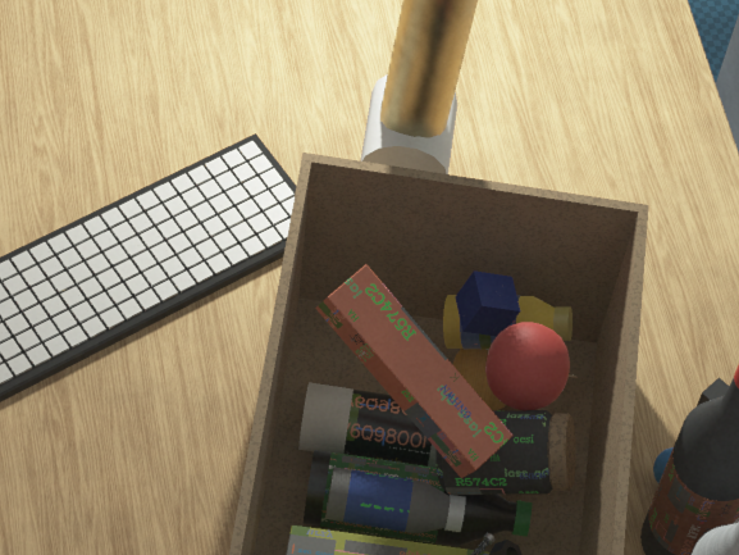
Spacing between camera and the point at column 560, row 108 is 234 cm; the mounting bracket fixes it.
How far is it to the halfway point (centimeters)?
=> 117
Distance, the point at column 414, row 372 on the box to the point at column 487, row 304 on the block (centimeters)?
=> 14
